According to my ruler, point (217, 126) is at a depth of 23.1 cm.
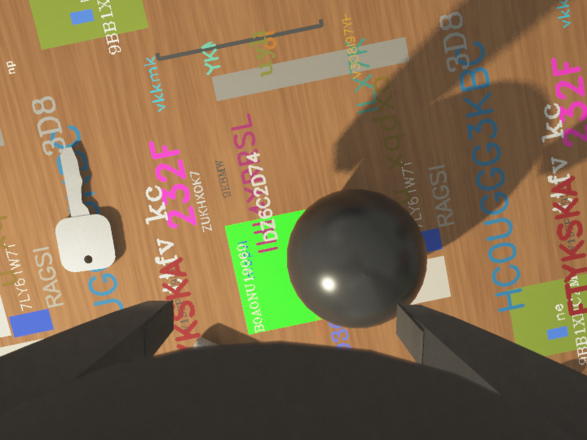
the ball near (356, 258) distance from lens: 17.4 cm
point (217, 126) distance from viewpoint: 23.1 cm
